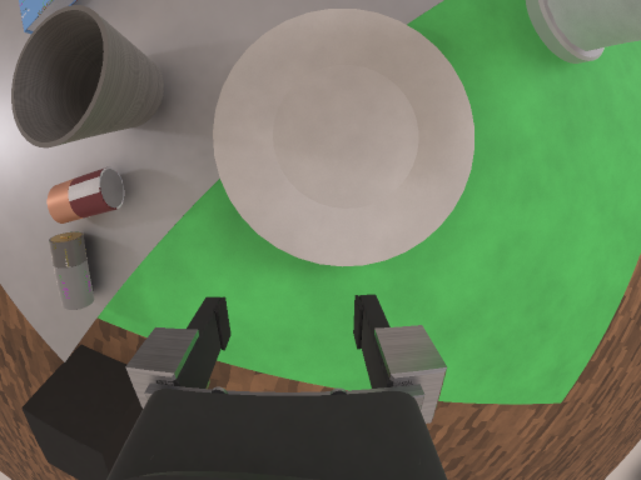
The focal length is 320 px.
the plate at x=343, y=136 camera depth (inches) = 8
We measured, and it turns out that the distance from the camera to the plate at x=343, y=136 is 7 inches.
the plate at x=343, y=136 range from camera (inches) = 7
